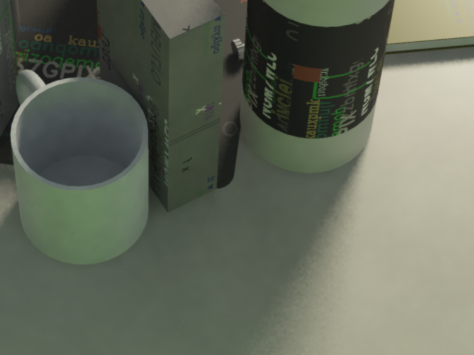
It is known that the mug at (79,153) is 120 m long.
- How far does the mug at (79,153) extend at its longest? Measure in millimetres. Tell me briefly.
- 120 m can't be right. It looks like about 118 millimeters.
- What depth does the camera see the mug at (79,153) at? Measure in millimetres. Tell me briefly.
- Its depth is about 1133 millimeters.
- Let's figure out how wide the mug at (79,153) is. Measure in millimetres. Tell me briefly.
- Something like 80 millimeters.
